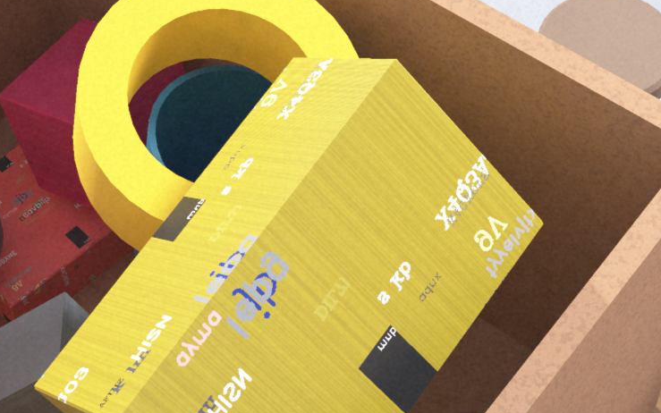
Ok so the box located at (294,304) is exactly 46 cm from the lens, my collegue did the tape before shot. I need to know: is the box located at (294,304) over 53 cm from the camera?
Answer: no
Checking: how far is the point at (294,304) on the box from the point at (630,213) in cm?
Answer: Straight line: 14 cm.
